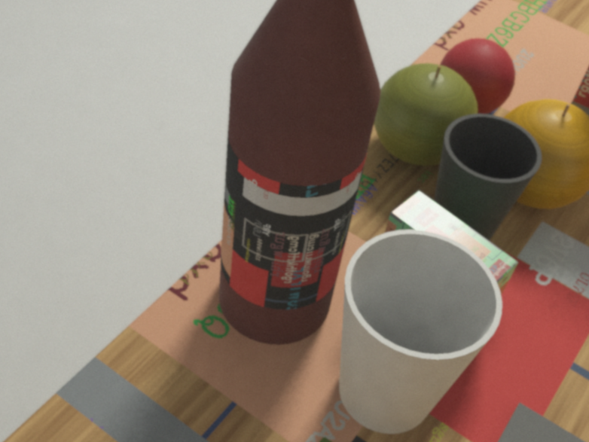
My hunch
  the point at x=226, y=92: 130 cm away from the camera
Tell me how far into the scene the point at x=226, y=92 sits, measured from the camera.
approx. 161.7 cm
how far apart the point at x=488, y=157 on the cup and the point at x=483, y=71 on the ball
approx. 9.5 cm
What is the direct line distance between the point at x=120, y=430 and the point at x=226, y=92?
approx. 120.9 cm
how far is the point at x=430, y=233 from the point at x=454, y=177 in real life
approx. 9.8 cm
